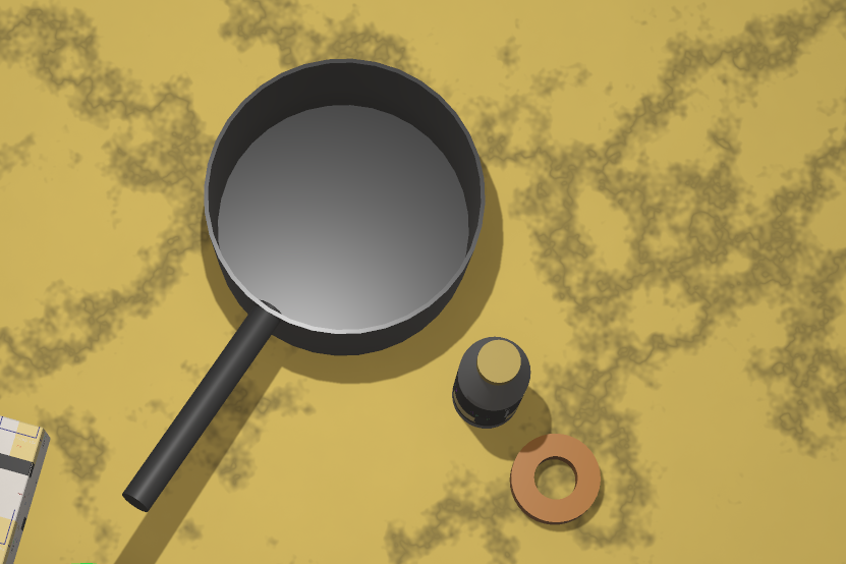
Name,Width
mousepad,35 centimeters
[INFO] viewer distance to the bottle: 197 centimeters.
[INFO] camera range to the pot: 214 centimeters.
